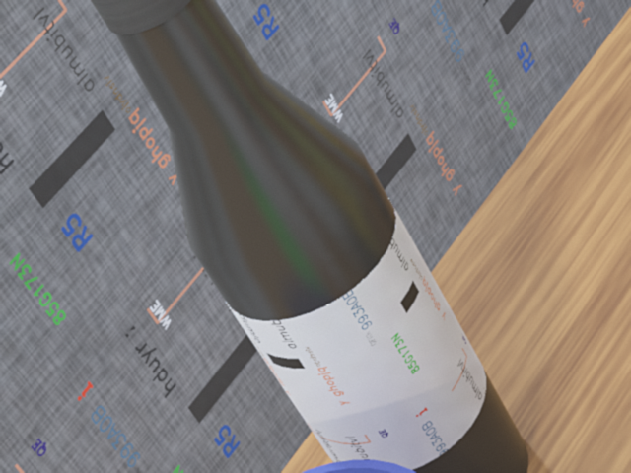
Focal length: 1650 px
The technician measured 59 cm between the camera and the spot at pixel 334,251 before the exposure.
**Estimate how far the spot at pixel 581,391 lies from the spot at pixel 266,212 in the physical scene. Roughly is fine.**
20 cm

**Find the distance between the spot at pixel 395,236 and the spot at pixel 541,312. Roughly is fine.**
17 cm

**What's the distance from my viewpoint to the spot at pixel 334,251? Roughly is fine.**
59 cm

